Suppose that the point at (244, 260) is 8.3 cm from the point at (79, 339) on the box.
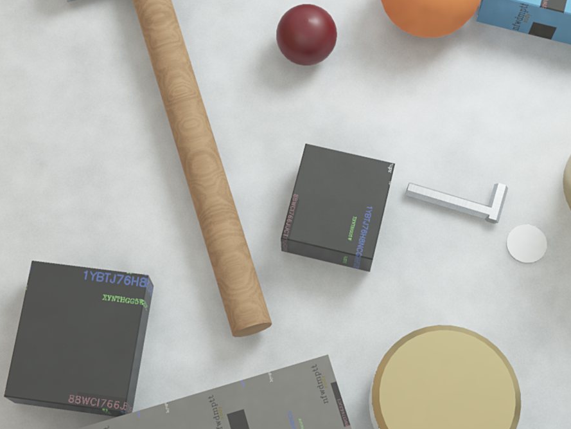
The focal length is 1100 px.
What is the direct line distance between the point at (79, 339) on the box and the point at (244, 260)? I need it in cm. 8.3 centimeters.
